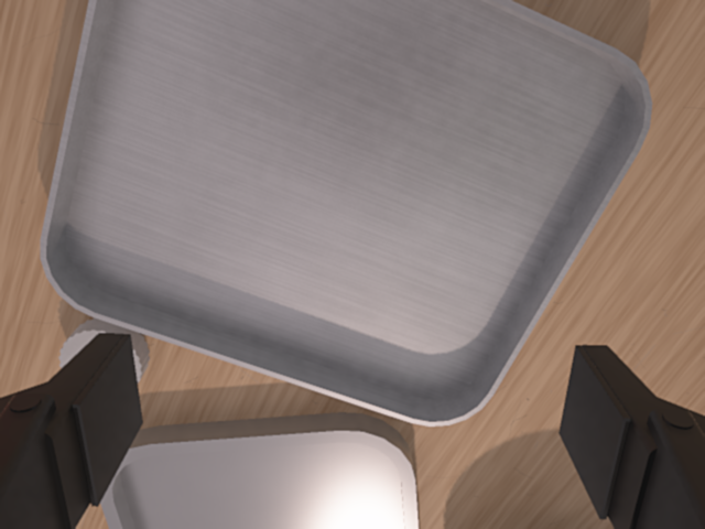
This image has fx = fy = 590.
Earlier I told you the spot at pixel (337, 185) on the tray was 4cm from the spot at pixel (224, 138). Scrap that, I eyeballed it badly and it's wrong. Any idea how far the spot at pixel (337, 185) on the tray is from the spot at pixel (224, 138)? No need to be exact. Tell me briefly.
5cm or so.
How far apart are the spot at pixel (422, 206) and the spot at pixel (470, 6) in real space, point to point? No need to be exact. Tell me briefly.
They're about 8cm apart.
